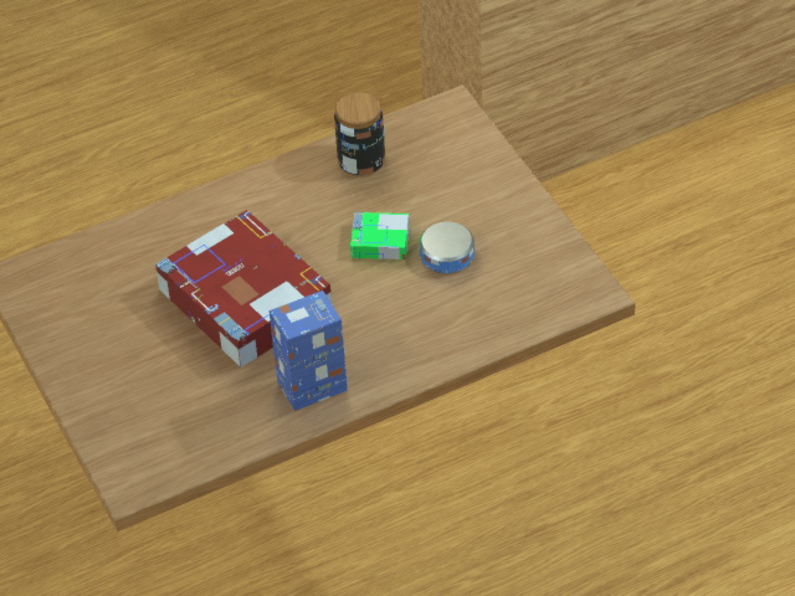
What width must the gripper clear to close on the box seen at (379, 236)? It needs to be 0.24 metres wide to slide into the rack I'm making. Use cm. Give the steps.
Depth ~ 394.9 cm
Edges: (352, 234), (408, 236)
Span in pixels = sqrt((408 - 352)**2 + (236 - 234)**2) = 56 px
Focal length ~ 2550 px
Actual span = depth * span in pixels / focal length = 394.9 * 56 / 2550 = 8.7 cm
